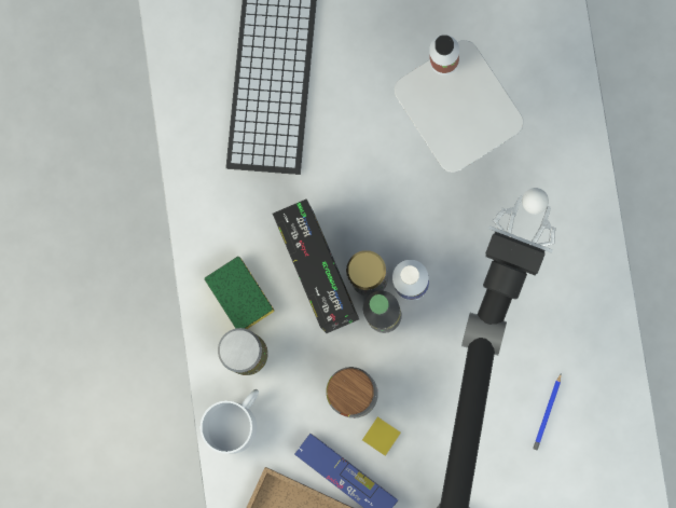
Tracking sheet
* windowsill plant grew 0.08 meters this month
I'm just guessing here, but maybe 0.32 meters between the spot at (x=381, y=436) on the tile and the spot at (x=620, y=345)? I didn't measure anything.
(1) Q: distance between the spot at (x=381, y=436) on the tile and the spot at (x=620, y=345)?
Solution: ~0.44 meters
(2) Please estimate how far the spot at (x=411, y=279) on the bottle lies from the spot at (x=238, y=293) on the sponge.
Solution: ~0.31 meters
